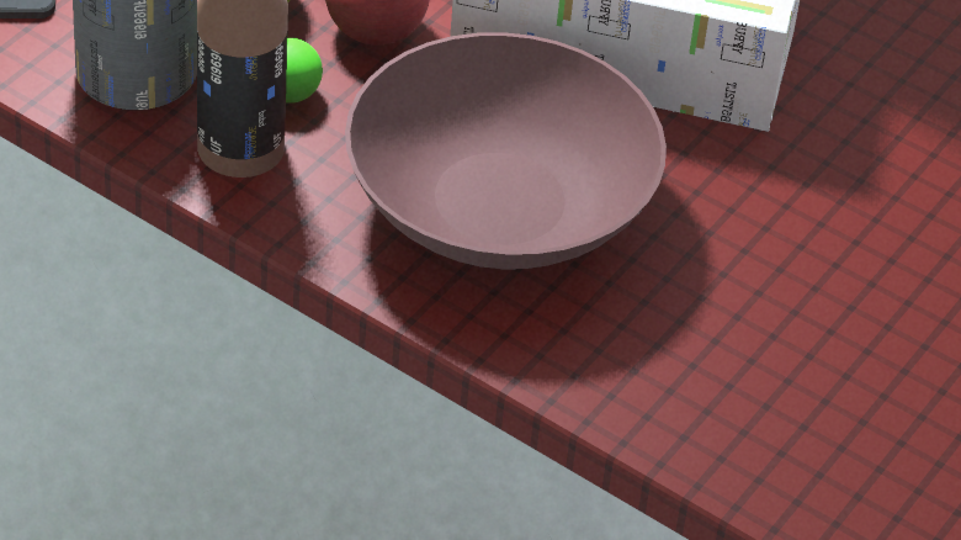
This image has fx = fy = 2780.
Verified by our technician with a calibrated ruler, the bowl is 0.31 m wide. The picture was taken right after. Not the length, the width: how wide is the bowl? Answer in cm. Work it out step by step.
Physical span ≈ 31.0 cm (given)
Answer: 31.0 cm
